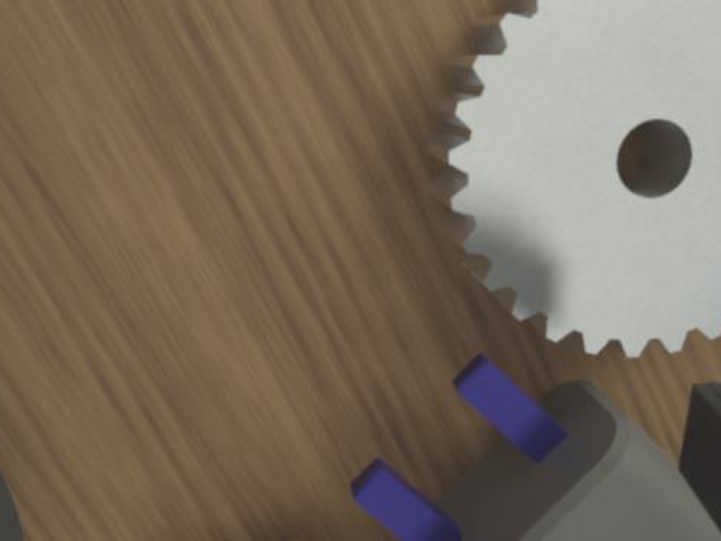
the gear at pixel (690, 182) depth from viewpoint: 12 cm
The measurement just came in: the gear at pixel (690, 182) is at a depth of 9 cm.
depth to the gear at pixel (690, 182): 9 cm
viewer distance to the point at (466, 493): 10 cm
